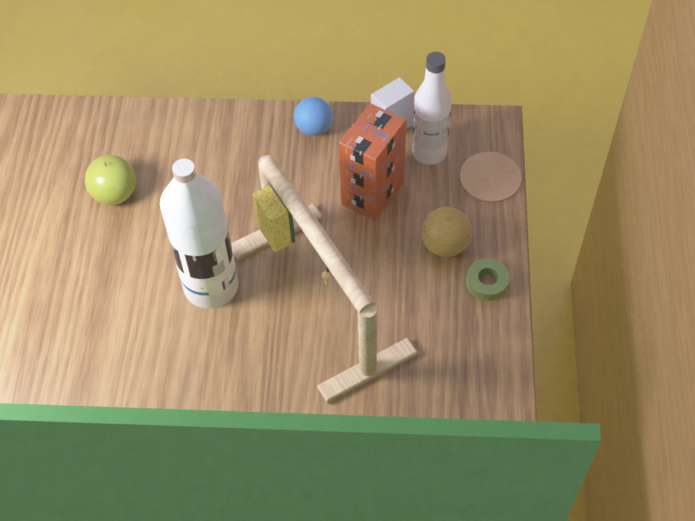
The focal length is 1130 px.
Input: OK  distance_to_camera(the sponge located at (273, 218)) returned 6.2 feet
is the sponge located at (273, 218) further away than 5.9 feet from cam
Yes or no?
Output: Yes.
